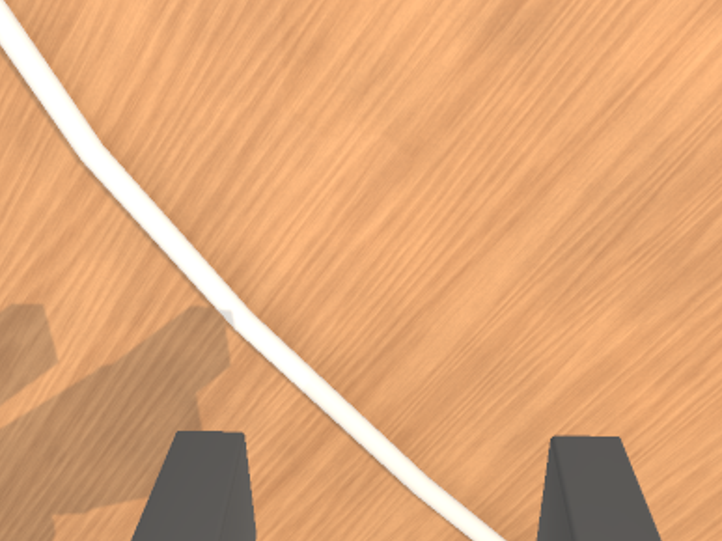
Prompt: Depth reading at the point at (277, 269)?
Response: 22.4 centimetres.

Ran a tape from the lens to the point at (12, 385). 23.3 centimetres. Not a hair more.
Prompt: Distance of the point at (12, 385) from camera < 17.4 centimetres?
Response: No.

